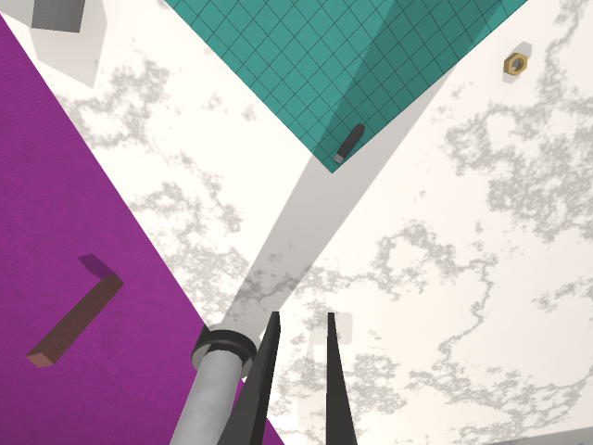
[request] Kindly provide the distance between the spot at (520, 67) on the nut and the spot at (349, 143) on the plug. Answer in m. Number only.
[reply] 0.166
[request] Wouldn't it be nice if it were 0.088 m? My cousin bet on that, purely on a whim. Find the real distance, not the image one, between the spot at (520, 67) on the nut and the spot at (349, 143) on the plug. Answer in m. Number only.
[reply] 0.166
